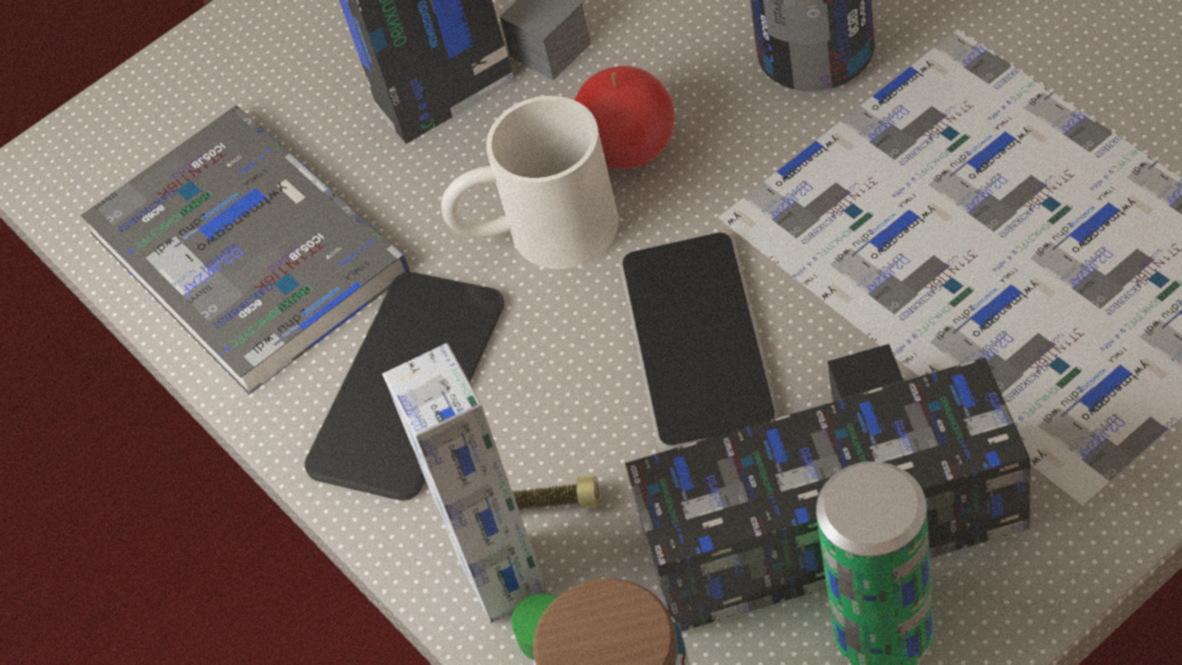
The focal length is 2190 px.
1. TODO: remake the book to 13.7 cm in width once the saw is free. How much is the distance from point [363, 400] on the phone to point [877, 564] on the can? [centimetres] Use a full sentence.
In the real scene, point [363, 400] on the phone and point [877, 564] on the can are separated by 37.5 cm, point to point.
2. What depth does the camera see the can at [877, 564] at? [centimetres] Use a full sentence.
Seen from the camera, the can at [877, 564] lies at a depth of 105.8 cm.
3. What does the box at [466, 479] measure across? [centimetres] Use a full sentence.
The true width of the box at [466, 479] is 3.8 cm.
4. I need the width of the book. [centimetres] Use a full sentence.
The span of the book from edge to edge is 13 cm.
